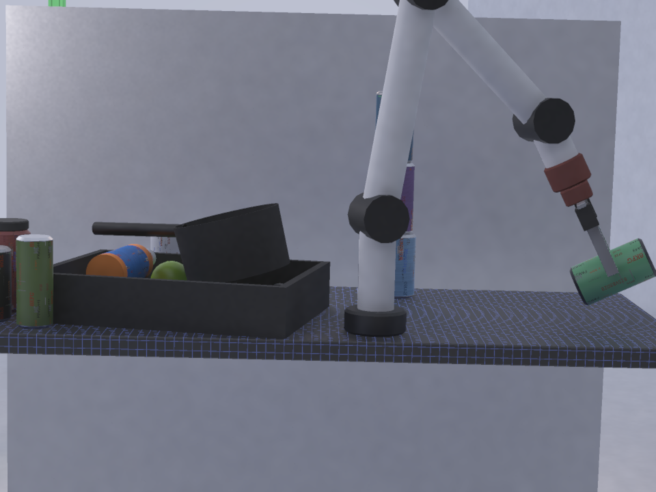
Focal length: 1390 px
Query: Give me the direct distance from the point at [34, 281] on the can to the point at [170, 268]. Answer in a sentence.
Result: The Euclidean distance from the point at [34, 281] on the can to the point at [170, 268] measures 0.29 meters.
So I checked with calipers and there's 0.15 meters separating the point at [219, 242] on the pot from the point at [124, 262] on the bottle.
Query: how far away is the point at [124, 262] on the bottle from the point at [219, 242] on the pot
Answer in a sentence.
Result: Going straight from the point at [219, 242] on the pot to the point at [124, 262] on the bottle covers 0.15 meters.
